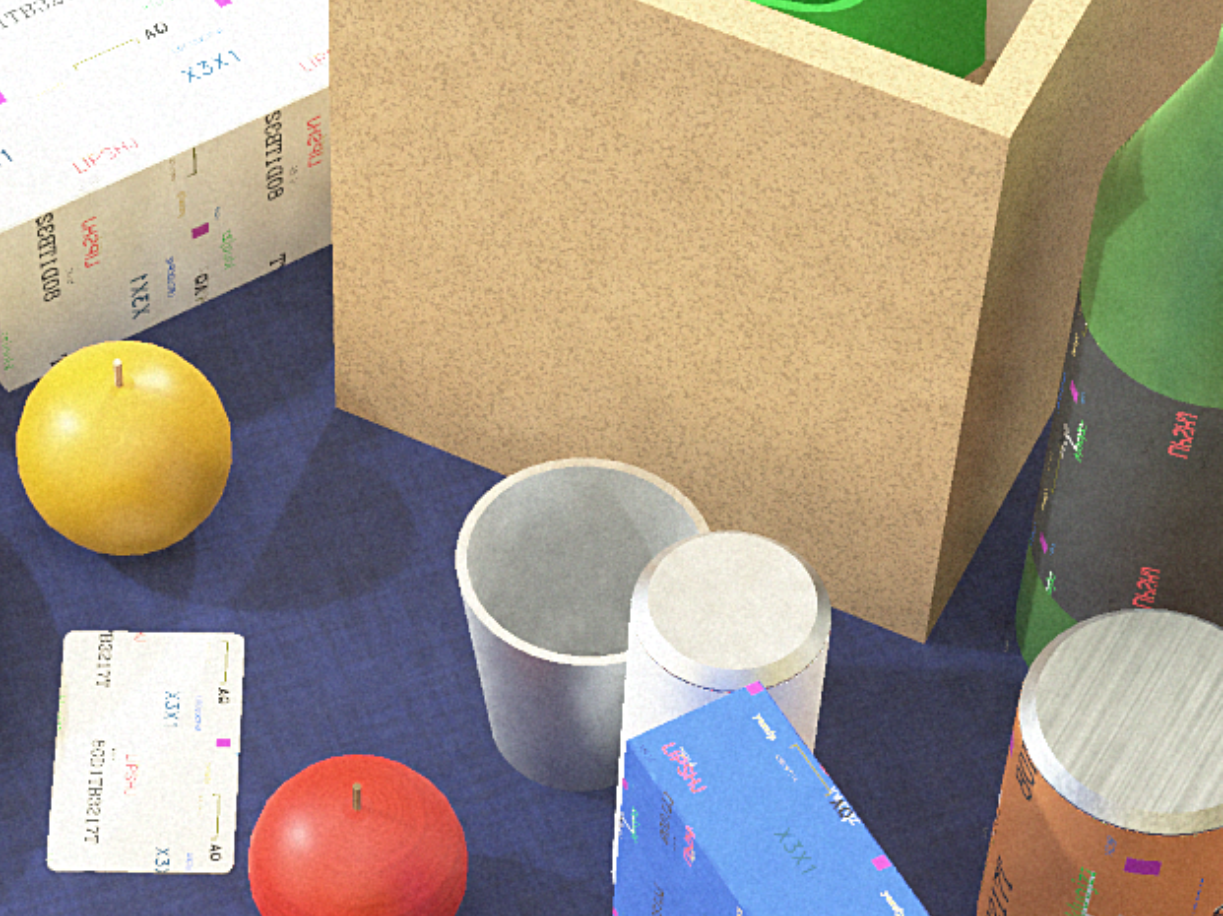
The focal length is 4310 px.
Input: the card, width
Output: About 0.05 m
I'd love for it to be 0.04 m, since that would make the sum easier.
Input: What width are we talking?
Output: About 0.05 m
